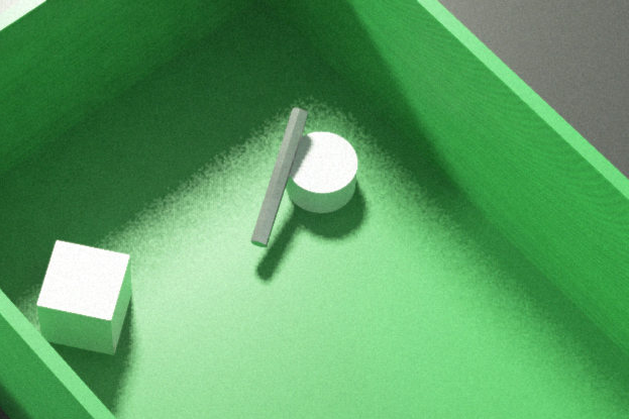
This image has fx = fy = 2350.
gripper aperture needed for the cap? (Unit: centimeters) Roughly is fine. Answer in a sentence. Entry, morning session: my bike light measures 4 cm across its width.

In reality, the cap is 3 cm wide.

